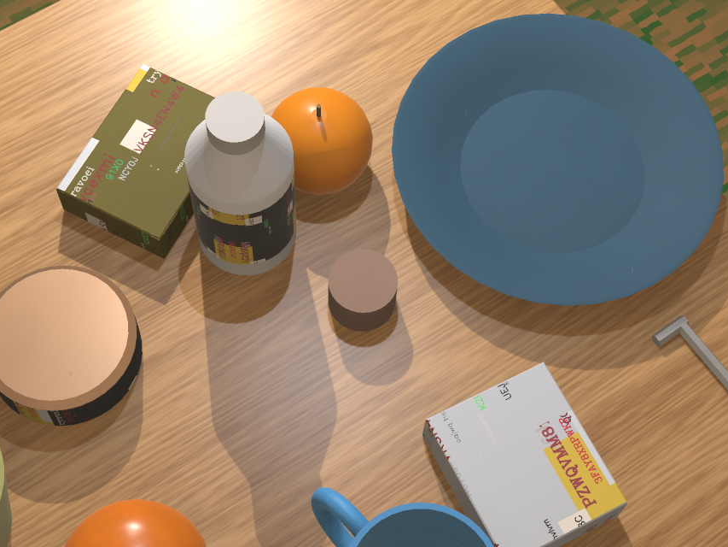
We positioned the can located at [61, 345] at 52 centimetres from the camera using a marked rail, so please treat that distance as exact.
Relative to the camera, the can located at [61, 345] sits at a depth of 52 centimetres.
